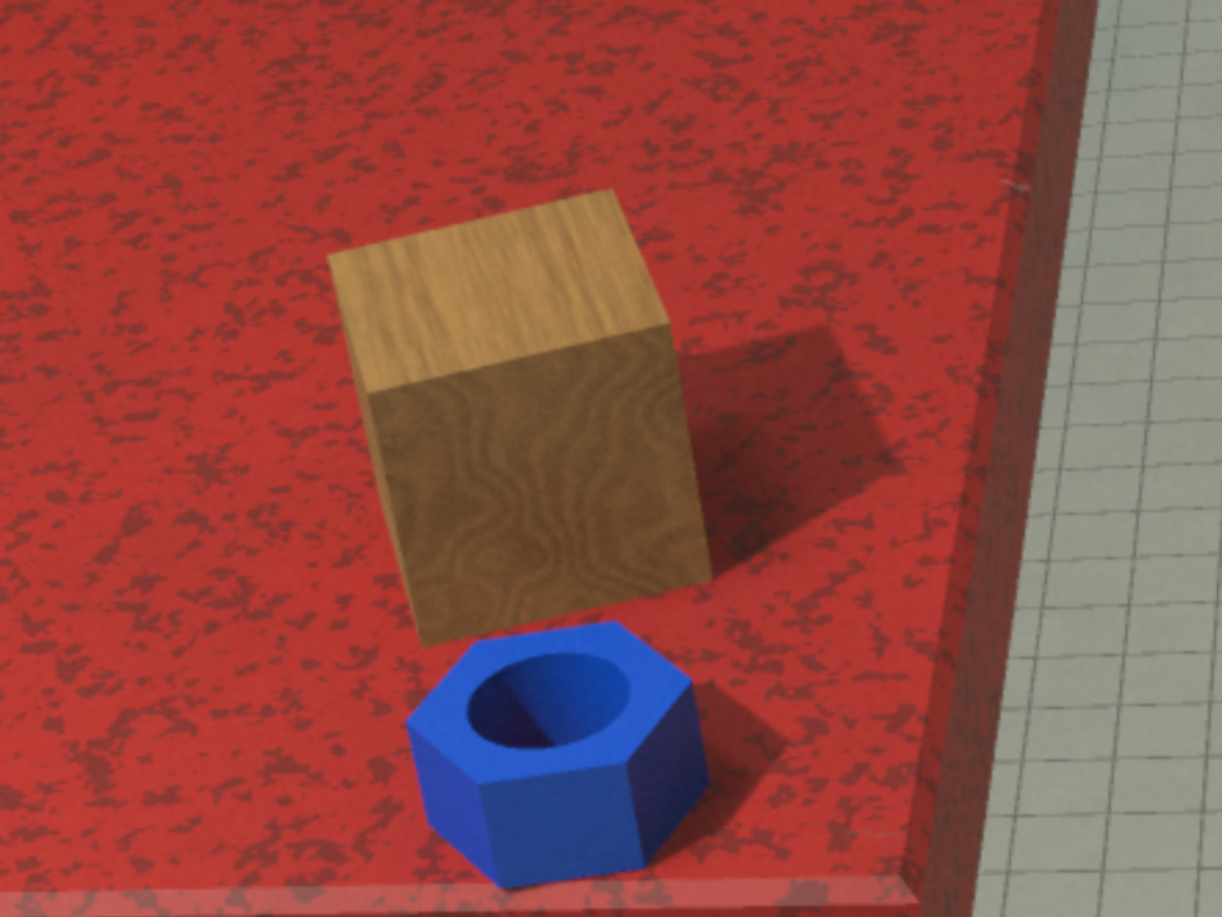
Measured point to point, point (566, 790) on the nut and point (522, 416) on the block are 5.1 centimetres apart.
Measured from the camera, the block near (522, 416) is 43.8 centimetres away.
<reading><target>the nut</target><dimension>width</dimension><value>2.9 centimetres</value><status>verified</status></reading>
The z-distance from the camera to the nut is 40.8 centimetres.
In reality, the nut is 2.9 centimetres wide.
